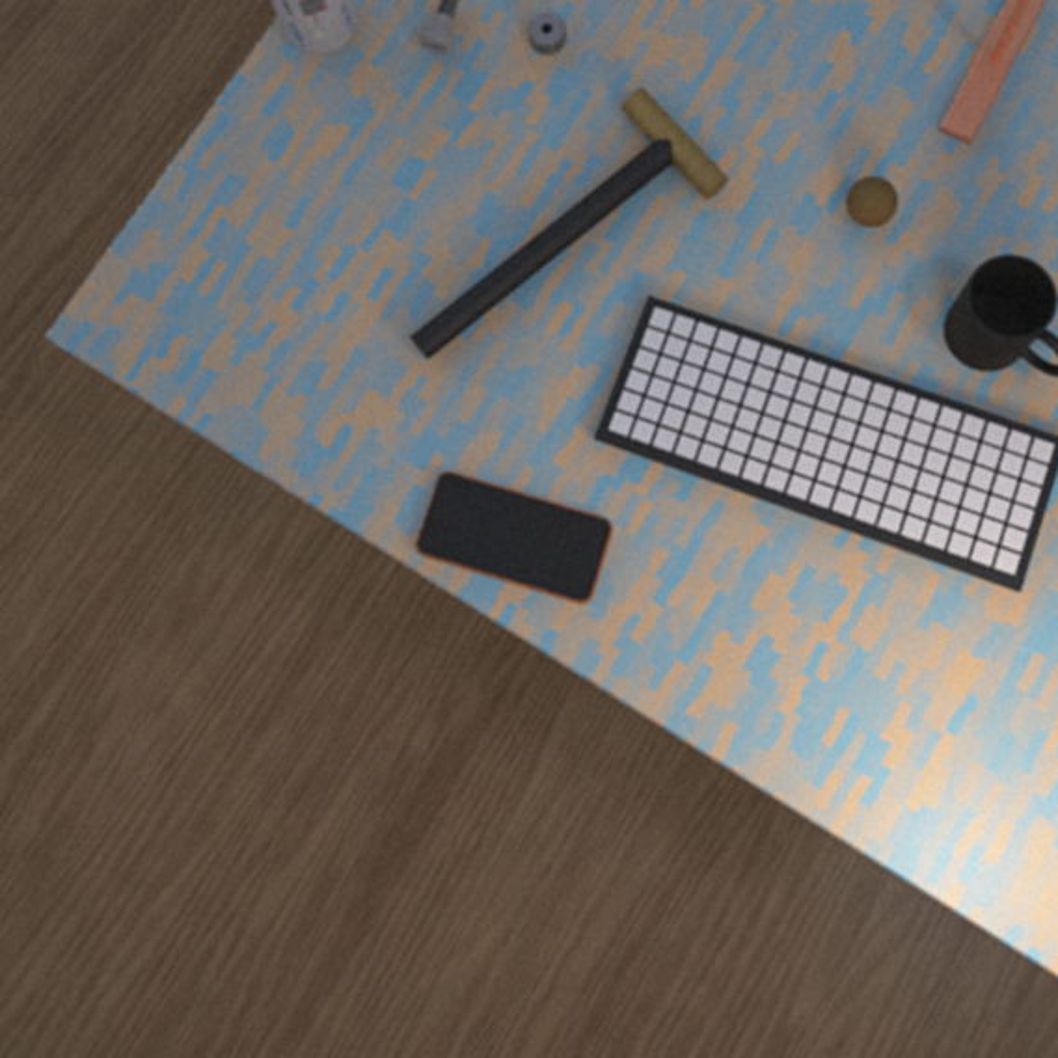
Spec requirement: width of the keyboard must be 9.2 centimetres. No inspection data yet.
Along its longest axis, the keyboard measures 35.4 centimetres.
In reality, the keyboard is 12.9 centimetres wide.
